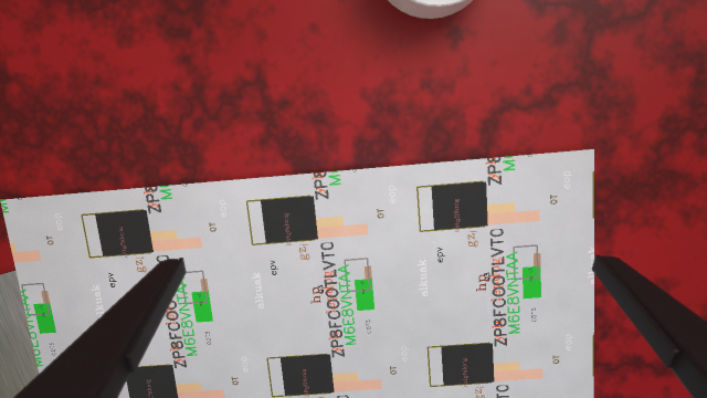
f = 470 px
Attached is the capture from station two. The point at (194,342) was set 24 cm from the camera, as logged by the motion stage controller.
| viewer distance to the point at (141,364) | 24 cm. |
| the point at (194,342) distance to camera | 24 cm. |
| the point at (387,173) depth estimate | 22 cm. |
